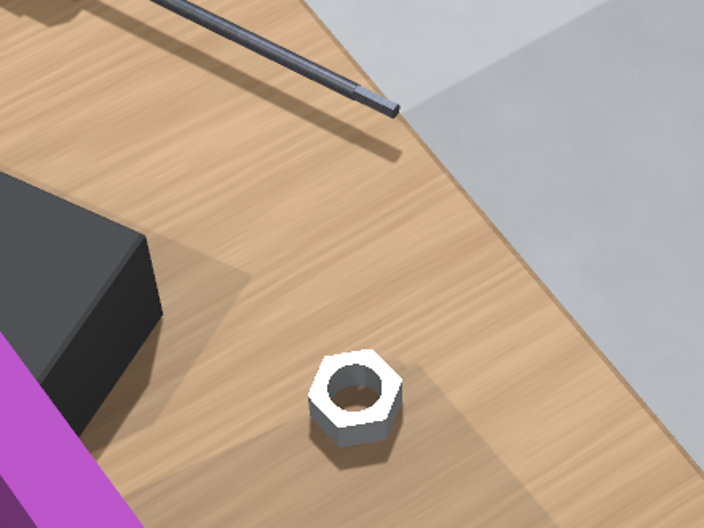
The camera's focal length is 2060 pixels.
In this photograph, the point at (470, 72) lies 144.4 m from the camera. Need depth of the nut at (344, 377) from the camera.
~40.4 cm
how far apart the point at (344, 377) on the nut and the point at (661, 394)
~91.6 cm
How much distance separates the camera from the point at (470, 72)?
I think there's been a mix-up: it looks like 144.4 cm, not 144.4 m.
